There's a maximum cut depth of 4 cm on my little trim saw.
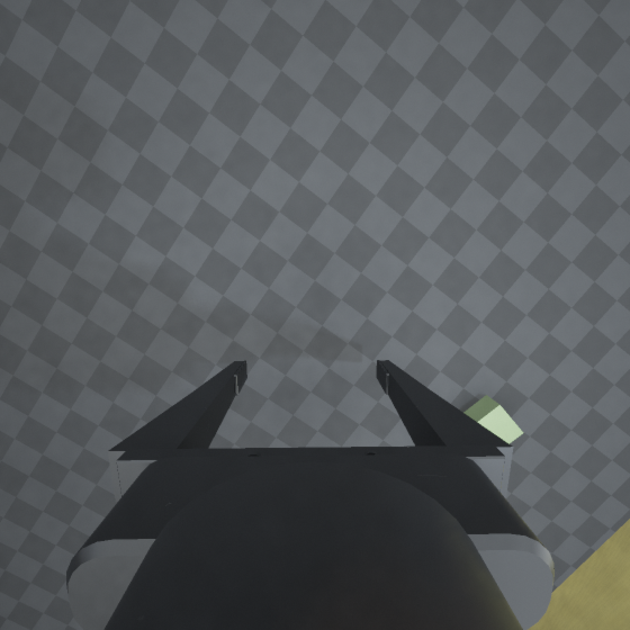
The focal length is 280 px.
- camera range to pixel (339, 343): 20 cm
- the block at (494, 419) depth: 19 cm
